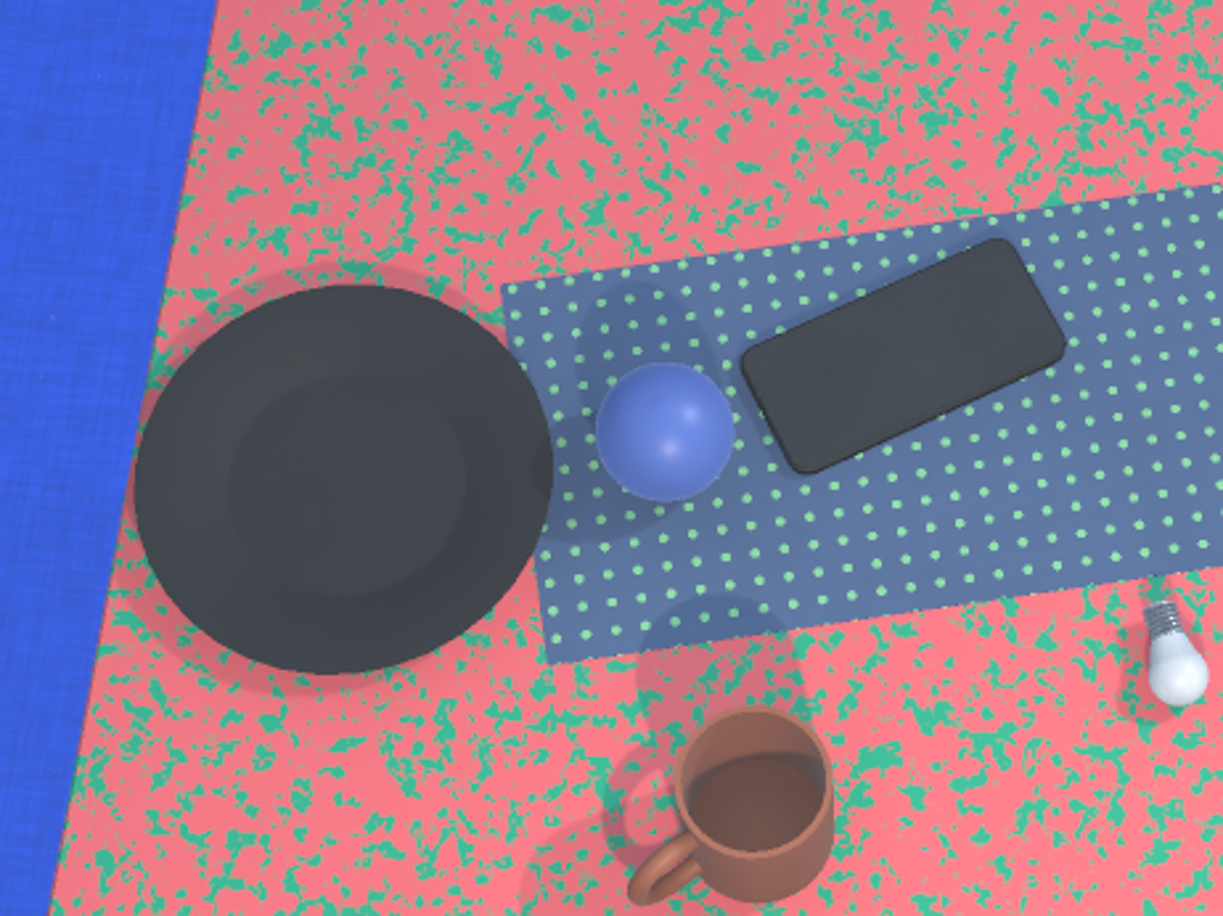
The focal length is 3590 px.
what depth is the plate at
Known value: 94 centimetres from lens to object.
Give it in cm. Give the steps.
Distance from the camera ≈ 94.0 cm (your figure)
There's nothing to calculate: the depth is 94.0 cm.
